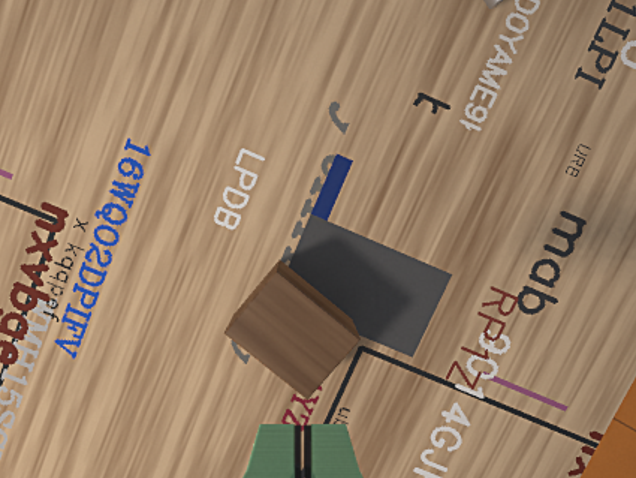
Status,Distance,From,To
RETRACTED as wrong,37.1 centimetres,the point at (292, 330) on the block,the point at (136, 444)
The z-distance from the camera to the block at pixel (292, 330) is 23.9 centimetres.
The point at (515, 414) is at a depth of 29.1 centimetres.
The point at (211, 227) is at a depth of 27.4 centimetres.
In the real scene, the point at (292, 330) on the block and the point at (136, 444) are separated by 12.8 centimetres, point to point.
